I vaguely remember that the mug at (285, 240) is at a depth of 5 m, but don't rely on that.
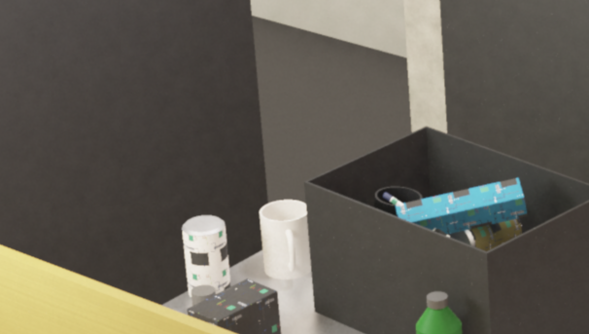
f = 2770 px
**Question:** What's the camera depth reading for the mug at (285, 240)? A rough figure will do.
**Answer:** Around 4.3 m.

